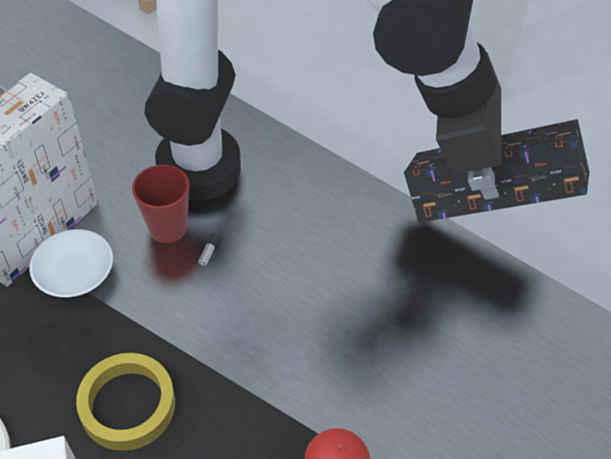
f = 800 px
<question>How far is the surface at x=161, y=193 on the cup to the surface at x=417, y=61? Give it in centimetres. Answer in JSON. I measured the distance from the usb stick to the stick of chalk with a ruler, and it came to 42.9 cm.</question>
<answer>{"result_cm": 37.8}</answer>
